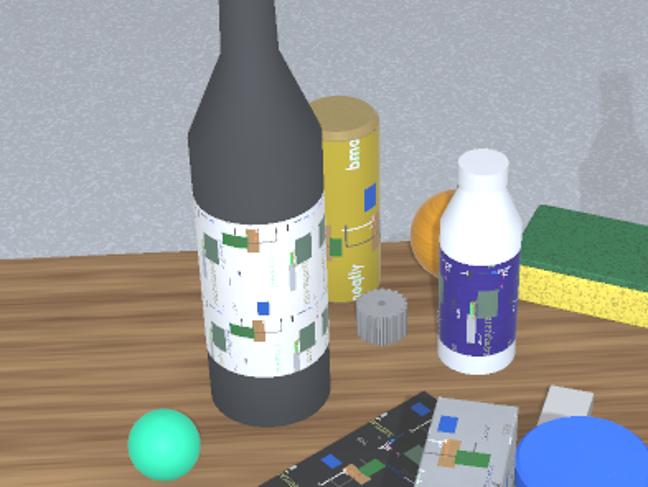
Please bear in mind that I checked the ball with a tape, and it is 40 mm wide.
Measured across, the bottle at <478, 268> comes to 47 mm.
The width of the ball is 40 mm.
